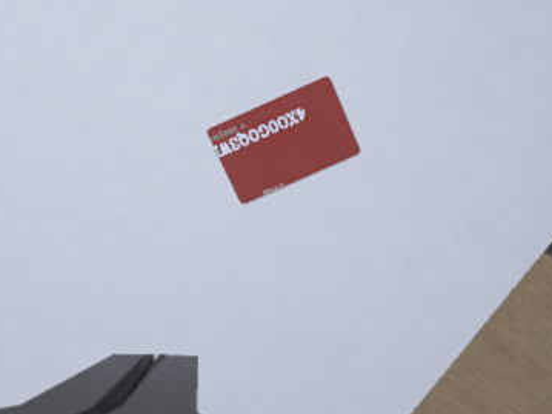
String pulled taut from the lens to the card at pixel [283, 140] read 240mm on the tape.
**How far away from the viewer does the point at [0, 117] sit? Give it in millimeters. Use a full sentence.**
Measured from the camera, the point at [0, 117] is 246 millimeters away.

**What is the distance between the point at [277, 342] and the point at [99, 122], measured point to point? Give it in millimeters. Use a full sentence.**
The direct distance between the point at [277, 342] and the point at [99, 122] works out to 156 millimeters.

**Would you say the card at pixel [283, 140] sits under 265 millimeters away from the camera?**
Yes.

